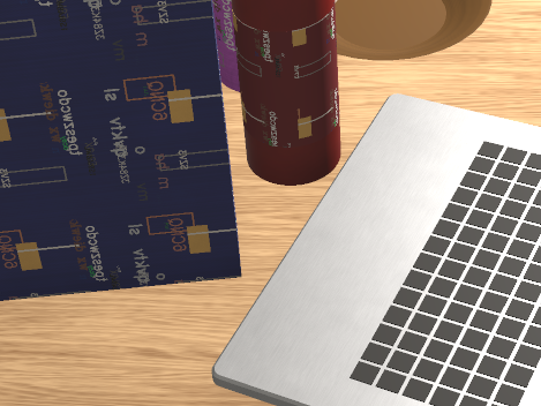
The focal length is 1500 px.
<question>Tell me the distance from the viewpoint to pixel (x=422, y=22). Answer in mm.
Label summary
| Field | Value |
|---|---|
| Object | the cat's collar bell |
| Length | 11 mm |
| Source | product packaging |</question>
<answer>1324 mm</answer>
